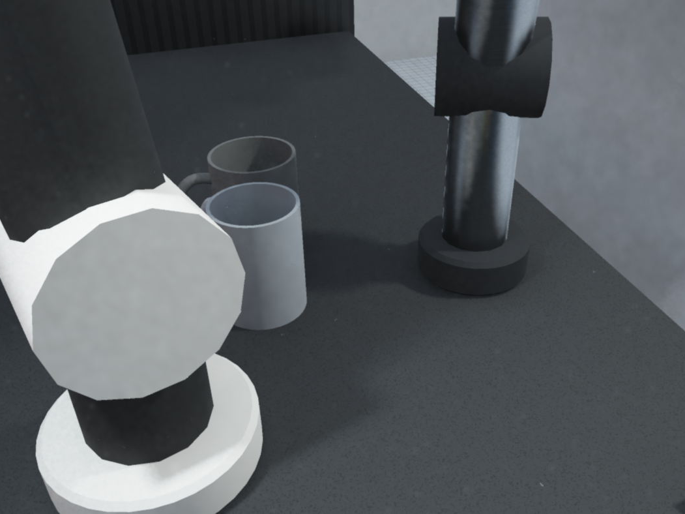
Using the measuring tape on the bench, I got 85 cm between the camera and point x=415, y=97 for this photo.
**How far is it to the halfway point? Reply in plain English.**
Going by the figure you gave, it's 42.5 cm.

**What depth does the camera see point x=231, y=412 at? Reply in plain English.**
That's 37.3 cm.

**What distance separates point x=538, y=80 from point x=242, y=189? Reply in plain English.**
Straight line: 20.9 cm.

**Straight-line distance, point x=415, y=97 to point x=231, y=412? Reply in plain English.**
It comes to 57.4 cm.

